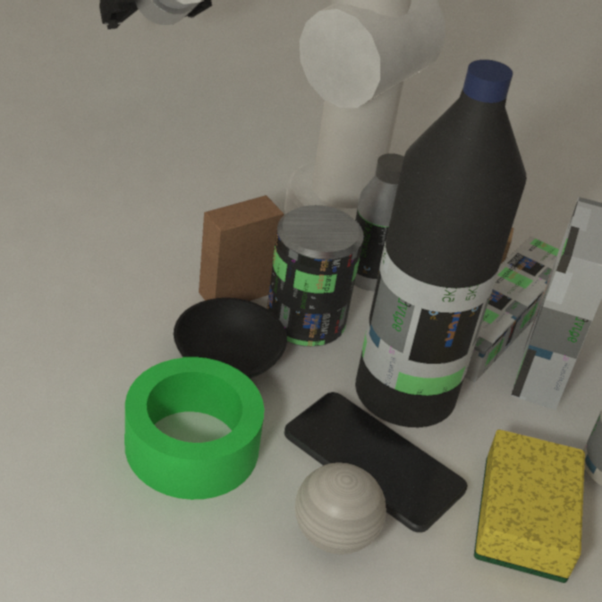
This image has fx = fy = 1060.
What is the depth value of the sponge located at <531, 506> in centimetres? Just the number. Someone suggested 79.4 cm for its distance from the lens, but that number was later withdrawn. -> 78.9
